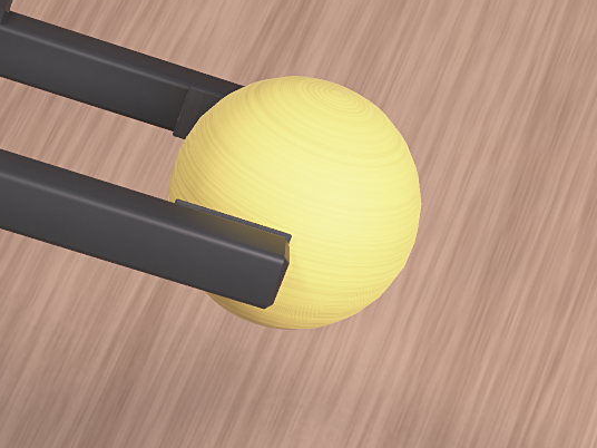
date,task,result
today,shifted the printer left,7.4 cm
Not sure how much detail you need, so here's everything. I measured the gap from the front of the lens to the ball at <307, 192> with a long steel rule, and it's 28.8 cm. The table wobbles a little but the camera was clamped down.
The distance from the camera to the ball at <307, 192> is 28.8 cm.
